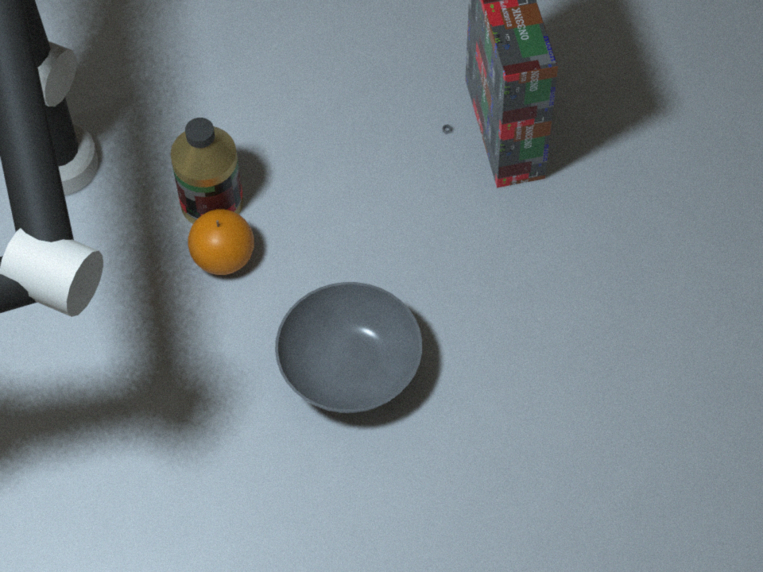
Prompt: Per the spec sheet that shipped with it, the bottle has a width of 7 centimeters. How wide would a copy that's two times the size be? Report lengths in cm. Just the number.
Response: 14

